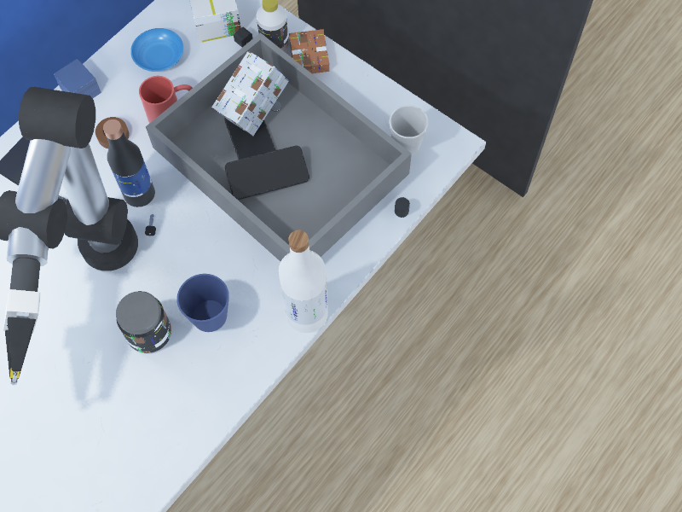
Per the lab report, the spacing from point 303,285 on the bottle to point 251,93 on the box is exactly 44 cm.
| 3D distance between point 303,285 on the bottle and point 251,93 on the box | 44 cm |
